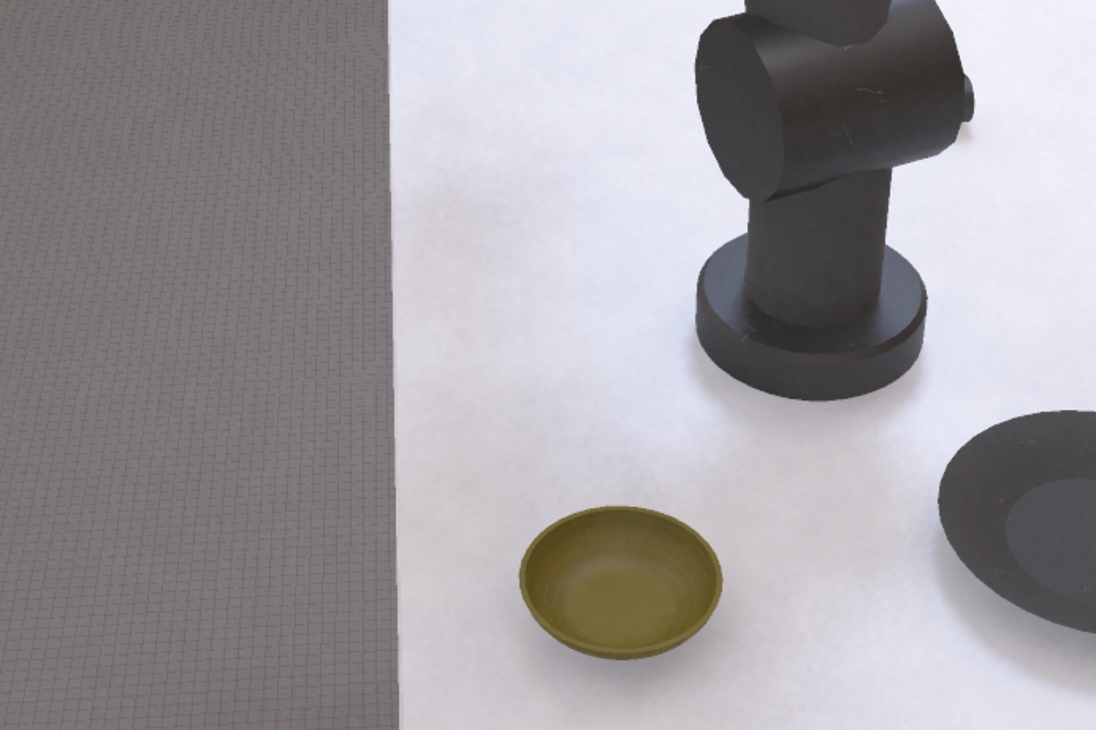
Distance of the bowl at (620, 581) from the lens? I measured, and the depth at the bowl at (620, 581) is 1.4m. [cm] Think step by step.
Distance from the camera = 140.0 cm (from the question)
There's nothing to calculate: the depth is 140.0 cm.
